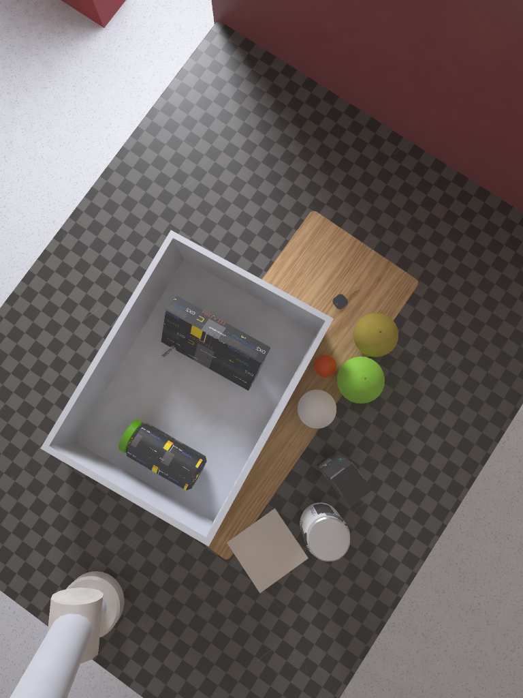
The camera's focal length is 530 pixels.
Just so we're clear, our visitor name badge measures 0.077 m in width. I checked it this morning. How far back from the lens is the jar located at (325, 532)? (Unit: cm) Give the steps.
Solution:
True size: about 6.7 cm
Edge pixels: (304, 538), (346, 524)
Size in pixels = sqrt((346 - 304)^2 + (538 - 524)^2) = 44 px
Depth = focal length * true size / size in pixels = 530 * 6.7 / 44 = 80.7 cm
